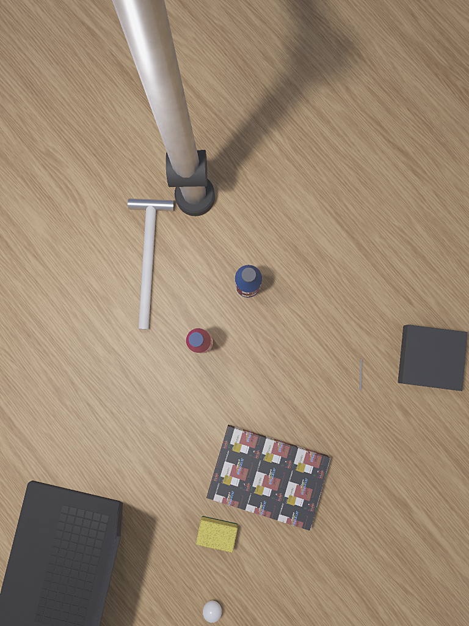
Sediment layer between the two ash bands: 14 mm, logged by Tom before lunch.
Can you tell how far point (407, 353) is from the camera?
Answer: ~1171 mm
